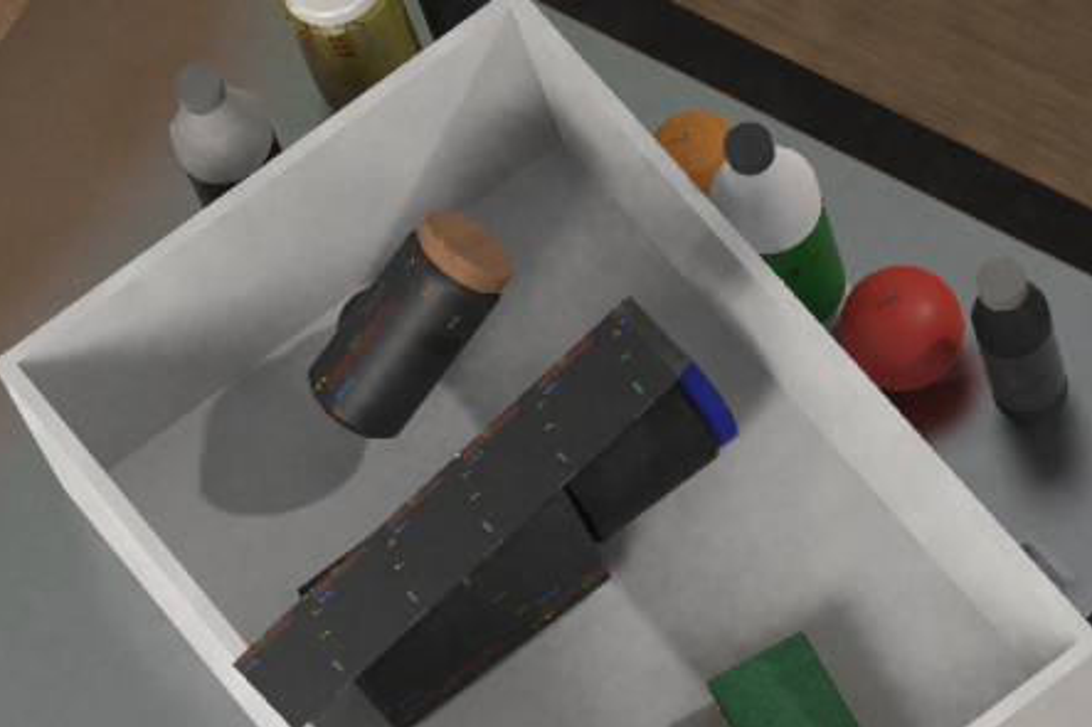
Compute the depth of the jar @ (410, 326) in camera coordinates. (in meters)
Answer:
4.04
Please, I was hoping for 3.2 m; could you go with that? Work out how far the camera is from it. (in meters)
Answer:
4.04
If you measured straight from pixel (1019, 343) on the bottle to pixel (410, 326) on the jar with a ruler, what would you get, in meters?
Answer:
0.38
